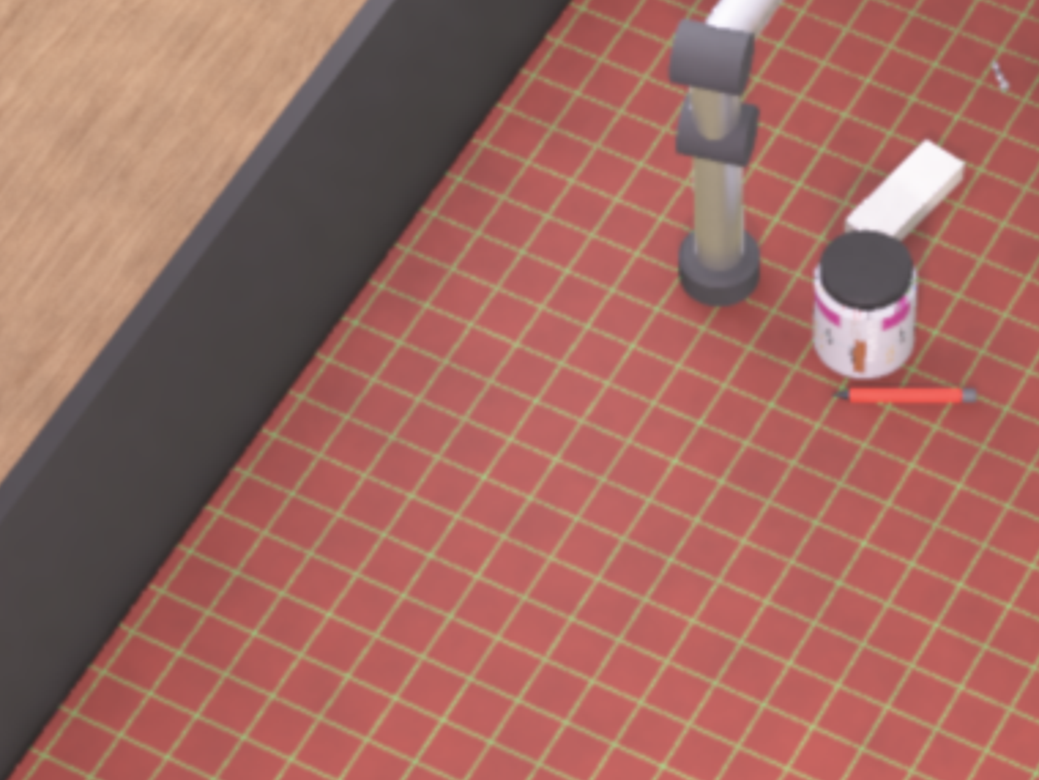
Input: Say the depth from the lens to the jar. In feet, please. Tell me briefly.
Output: About 12.3 ft.
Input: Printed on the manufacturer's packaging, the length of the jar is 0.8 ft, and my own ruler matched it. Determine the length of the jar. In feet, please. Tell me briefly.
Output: Based on your figure, 0.8 ft.
